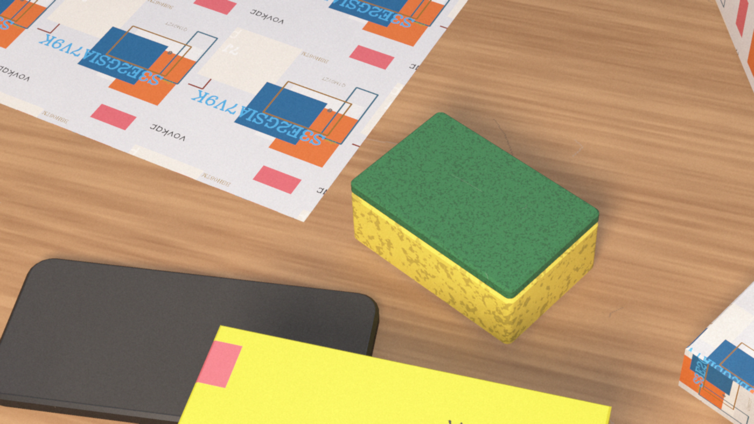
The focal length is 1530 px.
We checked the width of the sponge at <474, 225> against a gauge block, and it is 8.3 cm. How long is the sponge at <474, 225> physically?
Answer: 12 cm.
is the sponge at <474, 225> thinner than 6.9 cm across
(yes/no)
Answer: No.
